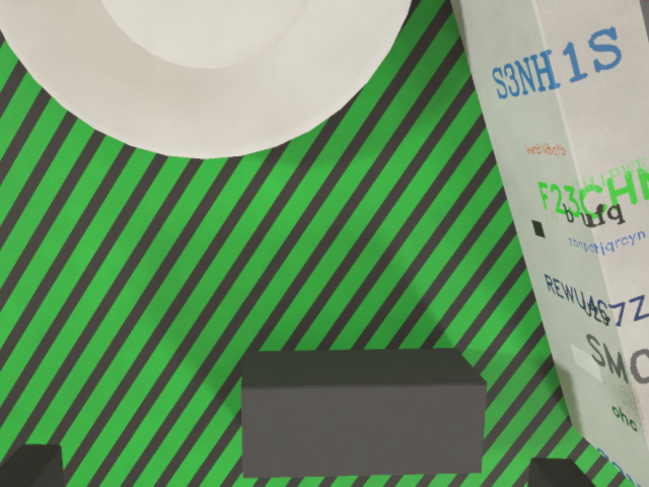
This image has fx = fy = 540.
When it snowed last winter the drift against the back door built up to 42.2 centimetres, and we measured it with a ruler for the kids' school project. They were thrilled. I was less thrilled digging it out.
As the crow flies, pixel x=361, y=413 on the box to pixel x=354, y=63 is 13.6 centimetres.
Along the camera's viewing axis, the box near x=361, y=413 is 21.4 centimetres out.
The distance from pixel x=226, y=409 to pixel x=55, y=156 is 13.5 centimetres.
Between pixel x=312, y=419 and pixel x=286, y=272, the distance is 6.4 centimetres.
